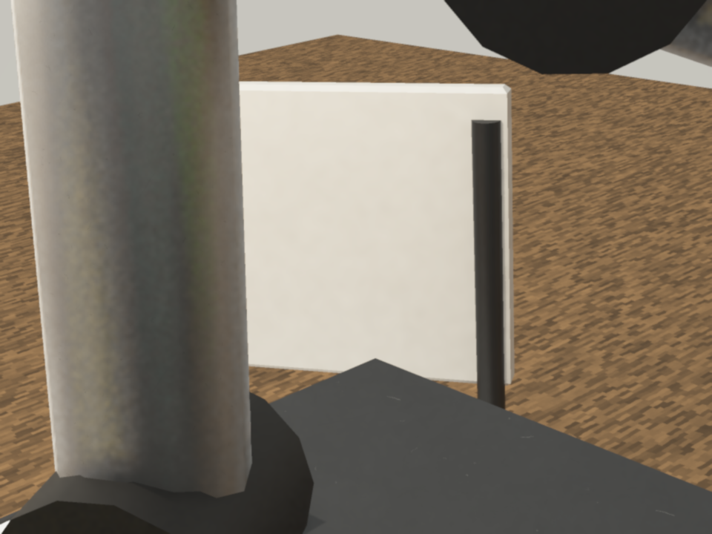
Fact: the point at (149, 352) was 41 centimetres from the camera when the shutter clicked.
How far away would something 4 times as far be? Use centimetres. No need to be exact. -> 164
